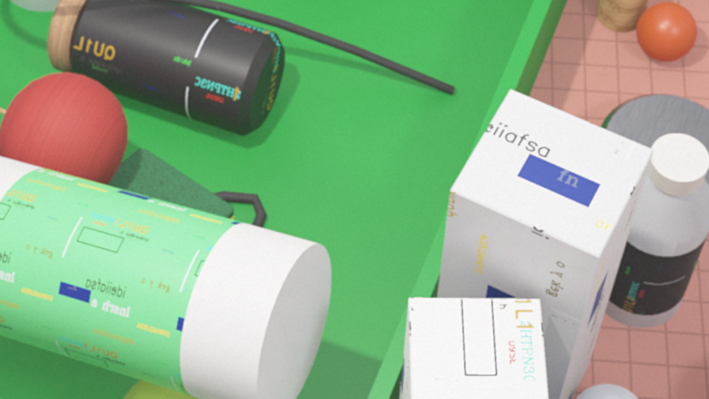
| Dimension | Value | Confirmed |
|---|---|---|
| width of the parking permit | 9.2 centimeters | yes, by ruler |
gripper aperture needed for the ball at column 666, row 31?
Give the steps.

Distance from the camera ≈ 97.8 cm
Opposite edges: (639, 45), (692, 18)
Apparent size = √((692 - 639)² + (45 - 18)²) = 59 px
Focal length ≈ 1530 px
Physical size = distance from the camera × apparent size / focal length = 97.8 × 59 / 1530 = 3.8 cm
